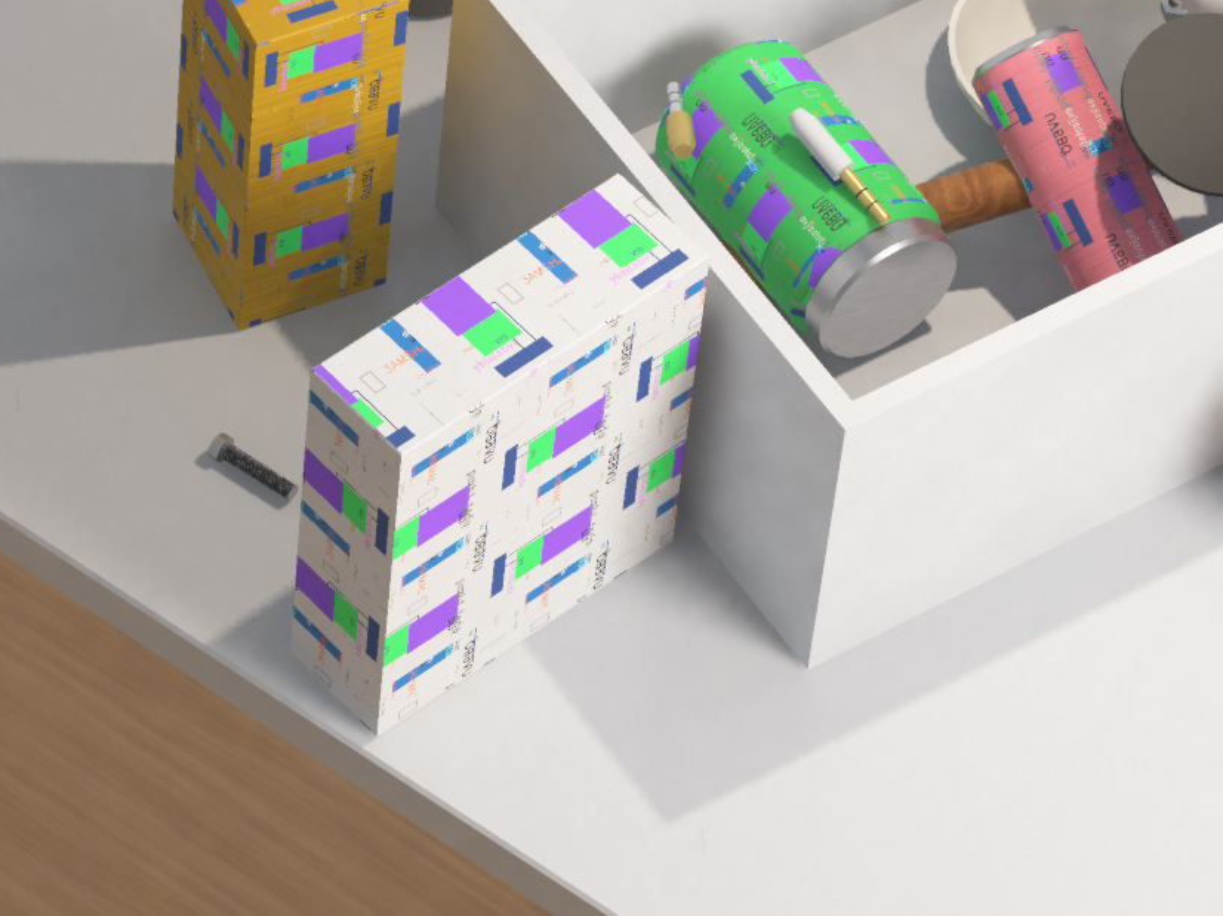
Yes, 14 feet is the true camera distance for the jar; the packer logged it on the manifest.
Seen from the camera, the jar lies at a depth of 14 feet.
